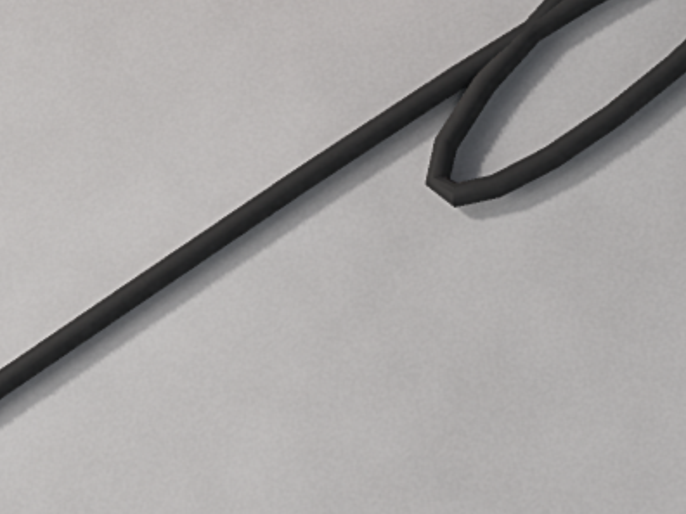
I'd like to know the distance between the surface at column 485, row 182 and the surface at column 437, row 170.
around 0.9 cm
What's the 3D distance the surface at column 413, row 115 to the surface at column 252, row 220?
around 3.5 cm
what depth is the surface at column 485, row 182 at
around 48.1 cm
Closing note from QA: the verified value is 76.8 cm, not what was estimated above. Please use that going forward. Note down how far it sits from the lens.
76.8 cm
